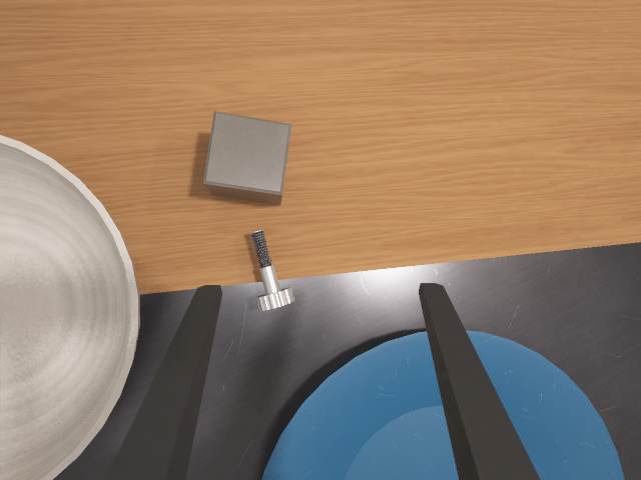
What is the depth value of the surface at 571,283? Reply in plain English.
The depth of the surface at 571,283 is 23.7 centimetres.
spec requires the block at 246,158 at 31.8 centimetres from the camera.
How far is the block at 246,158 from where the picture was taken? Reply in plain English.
In camera coordinates, the block at 246,158 has a depth of 18.1 centimetres.
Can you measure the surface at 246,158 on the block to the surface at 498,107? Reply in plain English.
A straight line from the surface at 246,158 on the block to the surface at 498,107 would be 15.6 centimetres long.
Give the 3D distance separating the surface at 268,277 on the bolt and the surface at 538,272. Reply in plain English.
The straight-line distance between the surface at 268,277 on the bolt and the surface at 538,272 is 16 centimetres.
